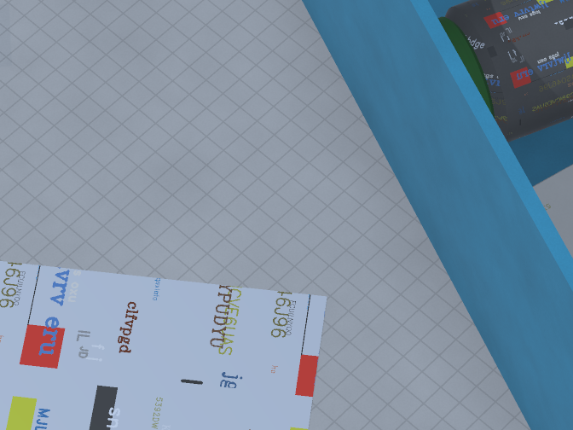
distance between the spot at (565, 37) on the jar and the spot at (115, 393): 0.3 m.
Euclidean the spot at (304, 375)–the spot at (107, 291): 0.1 m.
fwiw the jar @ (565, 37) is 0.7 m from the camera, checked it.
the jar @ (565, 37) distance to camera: 0.7 m.
